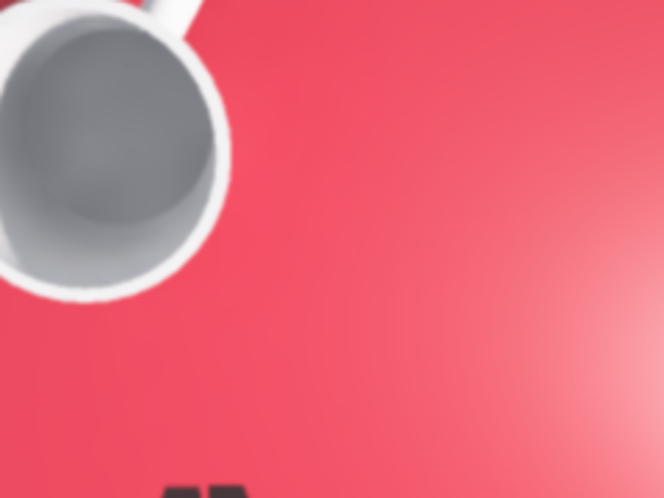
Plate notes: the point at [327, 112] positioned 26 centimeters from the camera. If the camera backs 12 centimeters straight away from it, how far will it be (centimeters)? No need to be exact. 38
